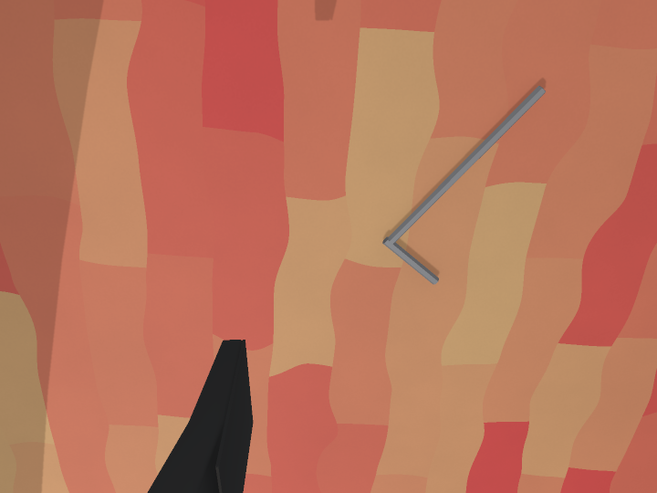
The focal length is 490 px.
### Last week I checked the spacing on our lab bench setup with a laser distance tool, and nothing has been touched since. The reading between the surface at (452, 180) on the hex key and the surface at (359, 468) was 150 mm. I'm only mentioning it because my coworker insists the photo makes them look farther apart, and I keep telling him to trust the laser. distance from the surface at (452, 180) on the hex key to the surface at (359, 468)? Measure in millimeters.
150 mm

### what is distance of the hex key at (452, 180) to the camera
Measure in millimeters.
175 mm

